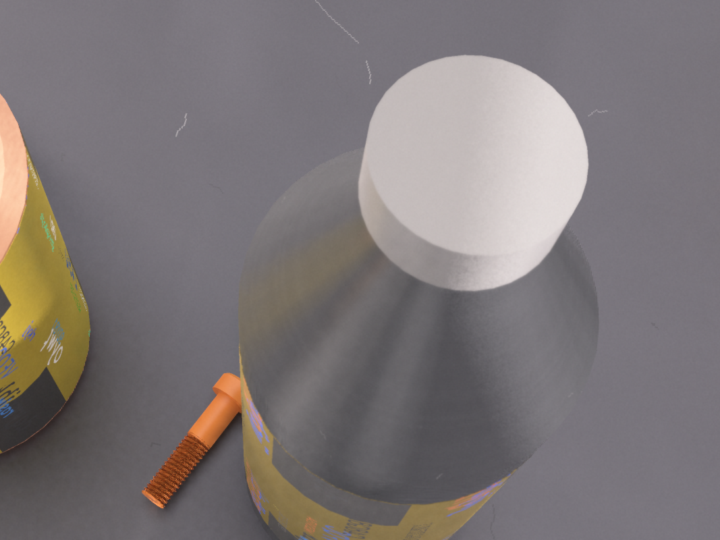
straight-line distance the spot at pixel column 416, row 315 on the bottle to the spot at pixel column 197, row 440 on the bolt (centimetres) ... 16.8
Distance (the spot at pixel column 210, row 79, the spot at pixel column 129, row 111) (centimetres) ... 2.8
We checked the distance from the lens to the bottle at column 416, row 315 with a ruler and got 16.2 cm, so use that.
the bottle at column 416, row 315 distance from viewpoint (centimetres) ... 16.2
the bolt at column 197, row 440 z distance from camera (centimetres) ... 30.3
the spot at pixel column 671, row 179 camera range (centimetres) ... 35.2
